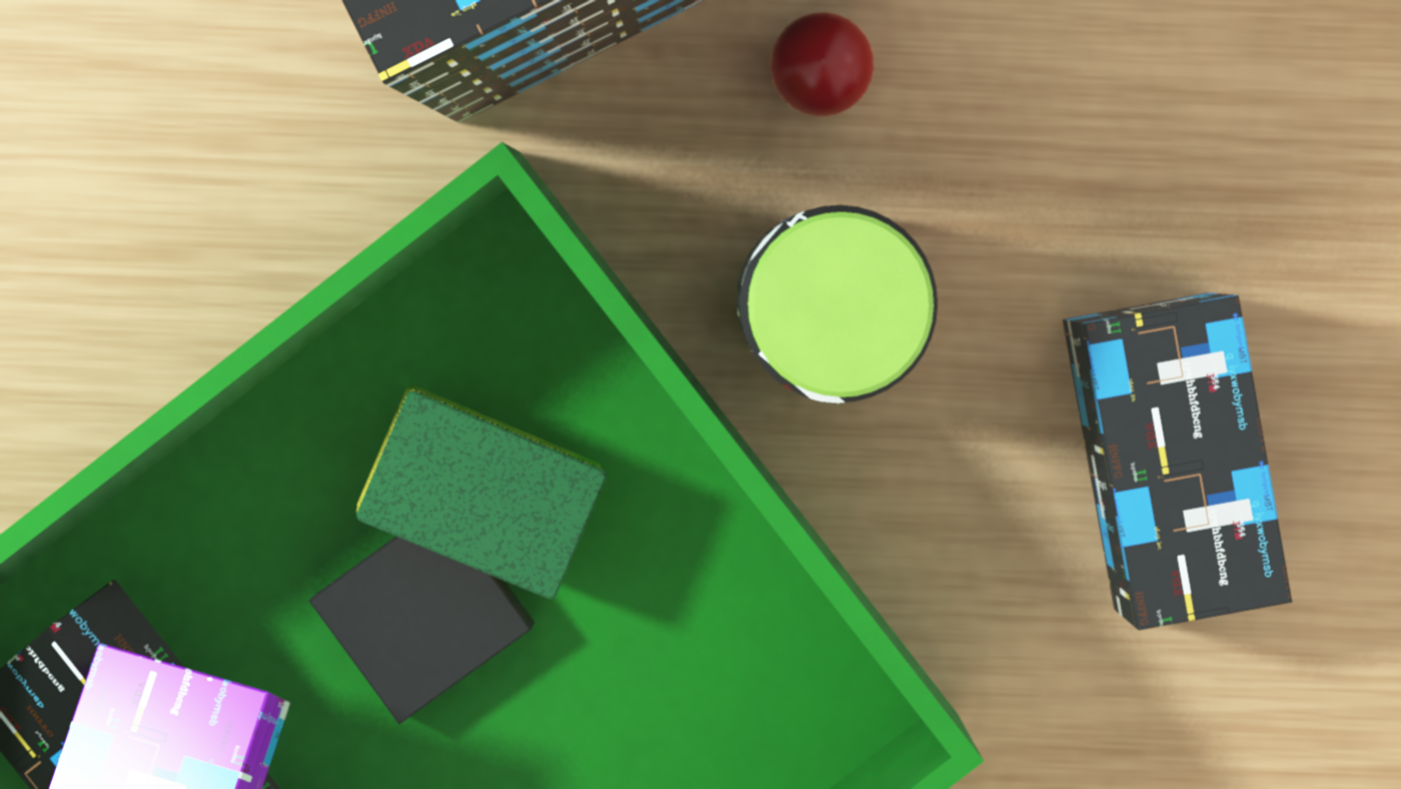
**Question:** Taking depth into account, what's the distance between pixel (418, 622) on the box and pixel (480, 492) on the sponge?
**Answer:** approximately 71 millimetres

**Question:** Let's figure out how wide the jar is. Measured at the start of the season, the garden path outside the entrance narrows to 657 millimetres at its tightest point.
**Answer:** approximately 76 millimetres

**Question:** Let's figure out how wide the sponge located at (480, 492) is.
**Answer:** approximately 58 millimetres

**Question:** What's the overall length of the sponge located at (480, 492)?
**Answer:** approximately 87 millimetres

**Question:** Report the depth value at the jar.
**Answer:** approximately 1155 millimetres

